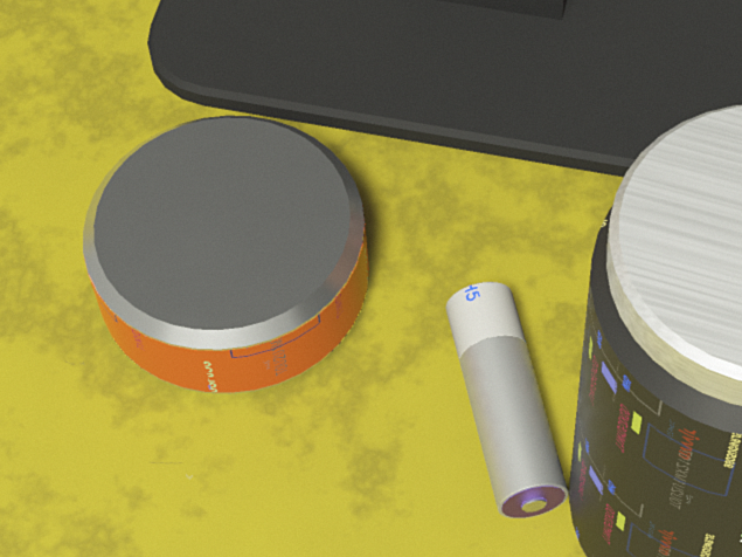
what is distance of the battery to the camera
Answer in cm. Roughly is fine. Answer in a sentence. The distance from the camera to the battery is 53cm.
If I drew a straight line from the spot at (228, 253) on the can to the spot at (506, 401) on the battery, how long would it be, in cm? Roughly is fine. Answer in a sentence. In the real scene, the spot at (228, 253) on the can and the spot at (506, 401) on the battery are separated by 9cm, point to point.
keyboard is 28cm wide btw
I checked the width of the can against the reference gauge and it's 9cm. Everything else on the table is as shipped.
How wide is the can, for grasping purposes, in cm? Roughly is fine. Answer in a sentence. The physical width of the can comes out to 9cm.
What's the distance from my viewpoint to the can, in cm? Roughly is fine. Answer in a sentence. The z-distance from the camera to the can is 58cm.
